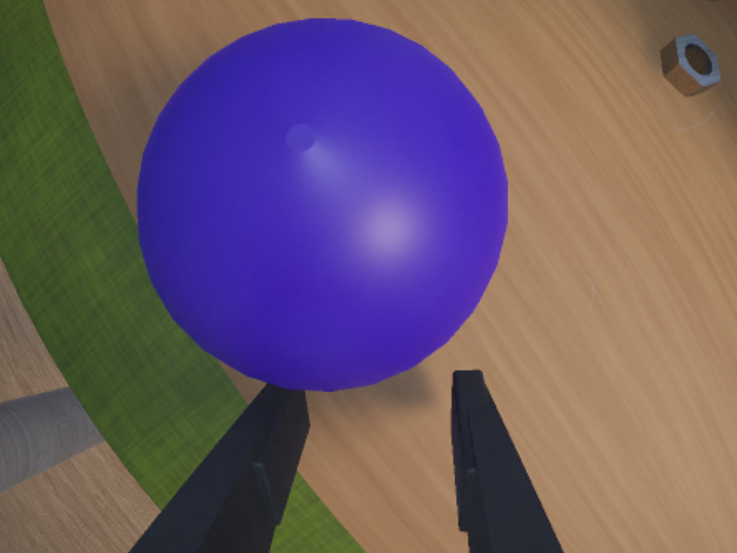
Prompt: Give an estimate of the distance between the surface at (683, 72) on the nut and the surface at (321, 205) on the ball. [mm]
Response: 138 mm

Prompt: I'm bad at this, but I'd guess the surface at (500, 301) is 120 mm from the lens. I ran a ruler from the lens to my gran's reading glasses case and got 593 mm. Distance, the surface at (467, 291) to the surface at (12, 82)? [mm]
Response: 167 mm

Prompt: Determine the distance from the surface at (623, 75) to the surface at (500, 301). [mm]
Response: 86 mm

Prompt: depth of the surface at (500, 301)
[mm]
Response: 117 mm

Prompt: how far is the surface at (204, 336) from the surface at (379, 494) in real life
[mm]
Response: 73 mm

